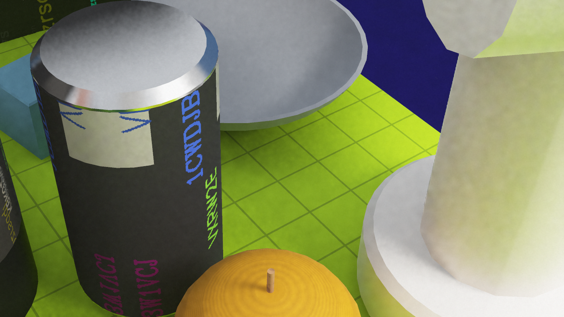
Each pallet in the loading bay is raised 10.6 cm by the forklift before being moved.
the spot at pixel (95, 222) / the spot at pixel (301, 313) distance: 8.8 cm
